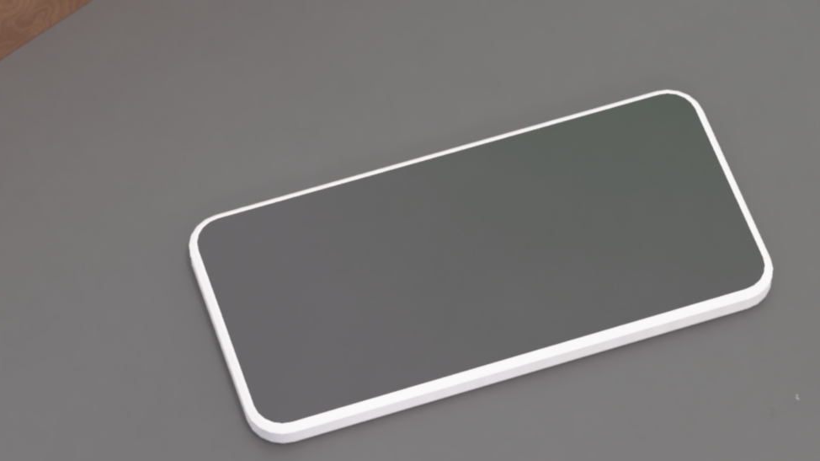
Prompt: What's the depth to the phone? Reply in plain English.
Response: Roughly 37.3 inches from the viewpoint.

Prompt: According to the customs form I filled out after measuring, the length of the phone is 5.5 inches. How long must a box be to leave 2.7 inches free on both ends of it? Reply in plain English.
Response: That would be 10.9 inches.

